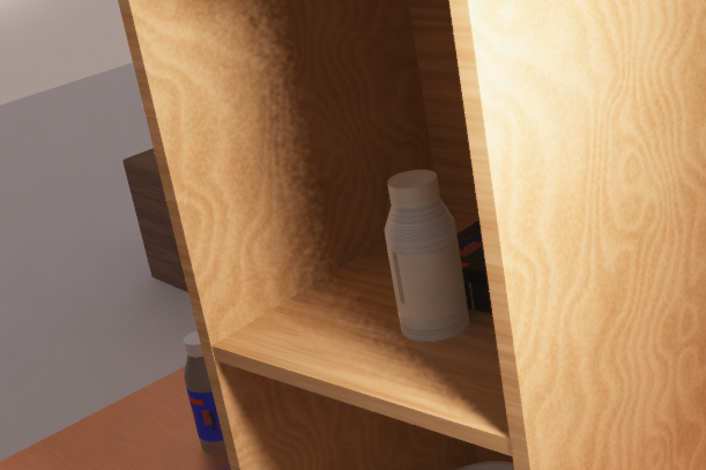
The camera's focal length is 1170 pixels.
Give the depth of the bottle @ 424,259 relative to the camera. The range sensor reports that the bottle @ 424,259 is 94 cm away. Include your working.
Depth = 94.0 cm, as given
Answer: 94.0 cm
